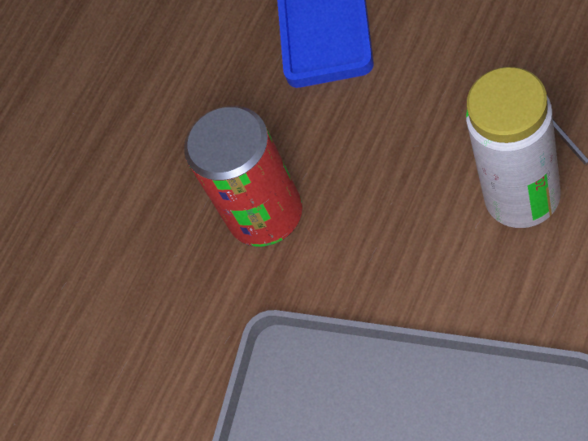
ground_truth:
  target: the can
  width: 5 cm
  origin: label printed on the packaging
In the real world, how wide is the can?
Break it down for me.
Actual size = 5.0 cm (your figure)
There's nothing to calculate: the width is 5.0 cm.
